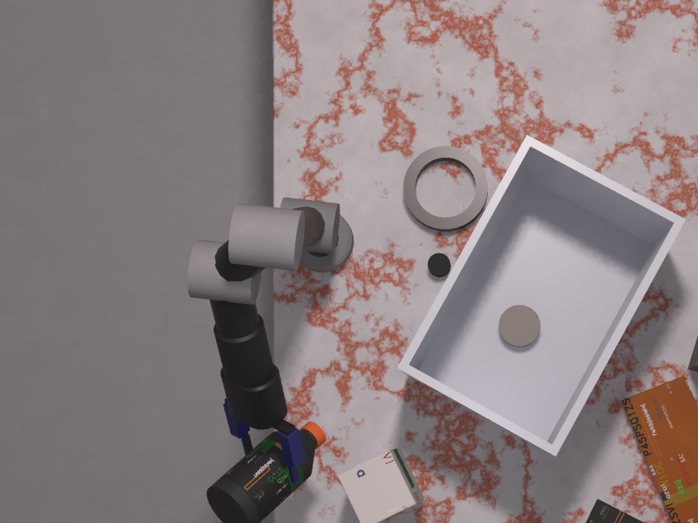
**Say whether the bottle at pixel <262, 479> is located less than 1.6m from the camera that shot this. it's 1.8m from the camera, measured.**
nope

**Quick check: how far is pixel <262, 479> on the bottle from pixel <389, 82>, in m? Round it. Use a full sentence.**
Measured in 3D, the distance from pixel <262, 479> on the bottle to pixel <389, 82> is 0.6m.

